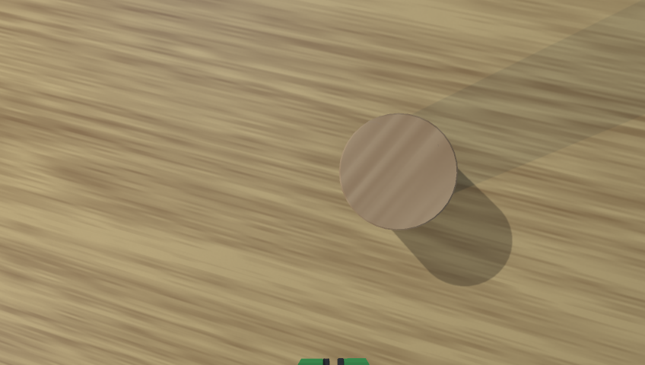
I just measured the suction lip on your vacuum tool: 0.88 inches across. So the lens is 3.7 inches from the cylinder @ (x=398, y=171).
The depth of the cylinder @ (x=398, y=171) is 3.7 inches.
